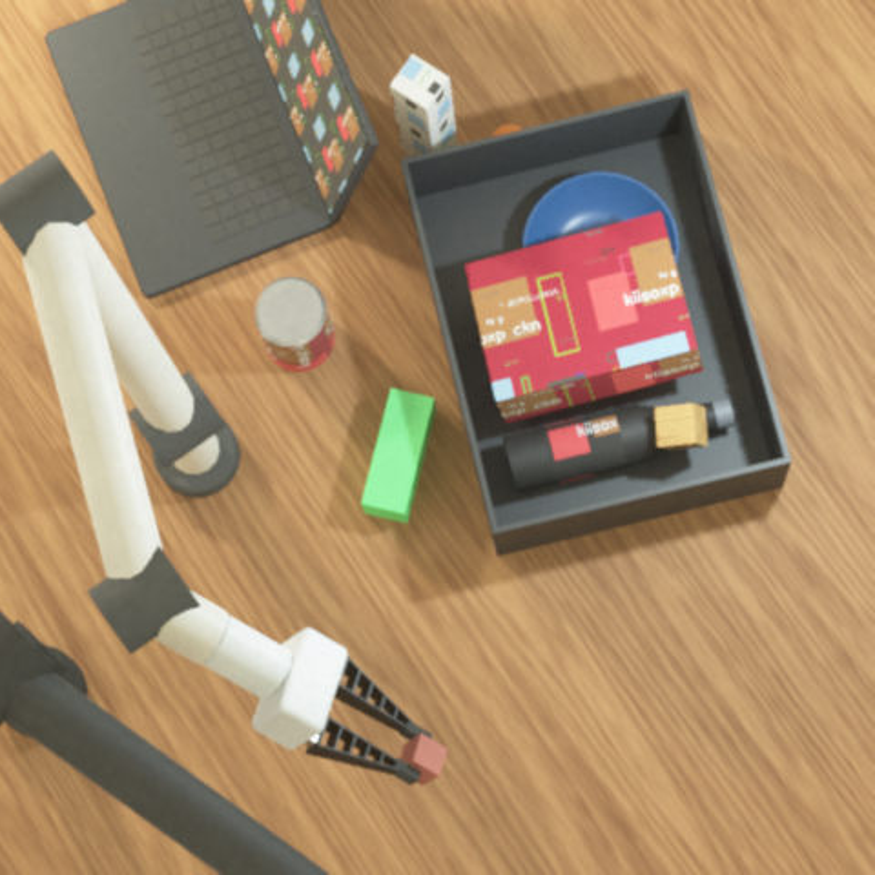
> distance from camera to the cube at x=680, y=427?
around 9.3 feet
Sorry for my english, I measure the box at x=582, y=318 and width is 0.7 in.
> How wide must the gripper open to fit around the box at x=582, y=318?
That 0.7 in doesn't fit this picture. I'd estimate 0.7 feet.
